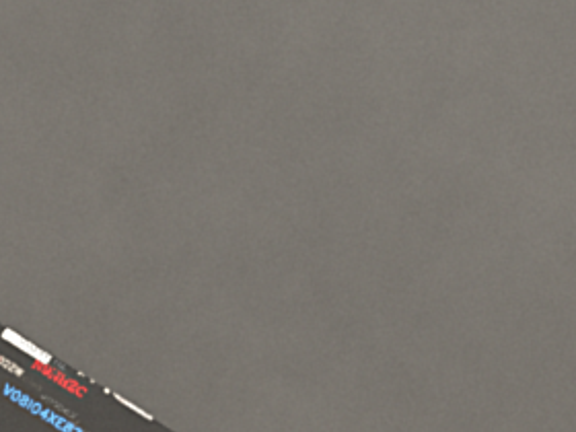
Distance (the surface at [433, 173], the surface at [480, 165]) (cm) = 1
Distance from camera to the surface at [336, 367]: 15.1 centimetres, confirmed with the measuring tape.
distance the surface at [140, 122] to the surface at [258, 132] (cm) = 2.4
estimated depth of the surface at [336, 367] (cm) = 15.1
